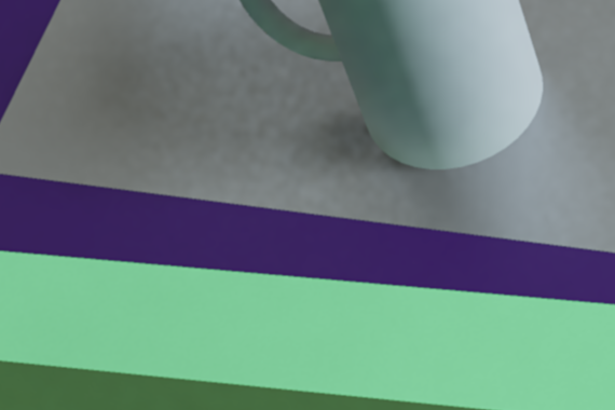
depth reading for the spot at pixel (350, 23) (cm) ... 111.4
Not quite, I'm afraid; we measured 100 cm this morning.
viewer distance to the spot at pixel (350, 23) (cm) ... 100
